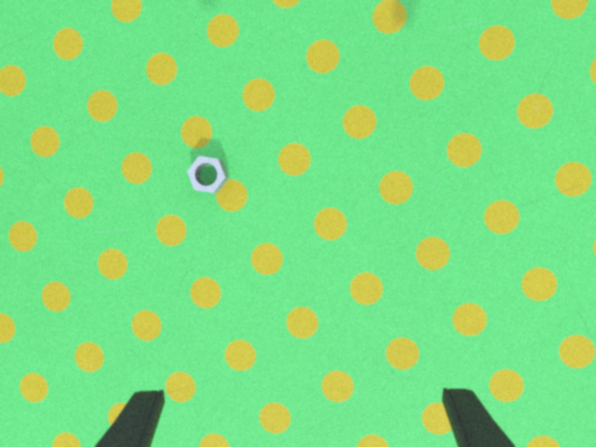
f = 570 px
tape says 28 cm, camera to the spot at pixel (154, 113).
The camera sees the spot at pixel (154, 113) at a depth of 28 cm.
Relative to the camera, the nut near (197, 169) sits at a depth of 27.3 cm.
